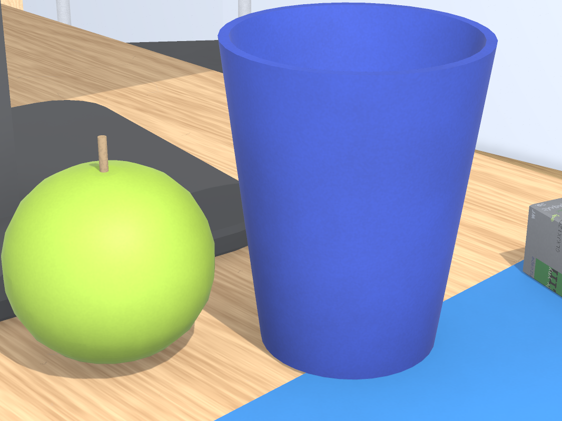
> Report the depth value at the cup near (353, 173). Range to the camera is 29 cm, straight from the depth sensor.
29 cm
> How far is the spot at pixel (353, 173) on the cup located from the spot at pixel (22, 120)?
25.3 cm
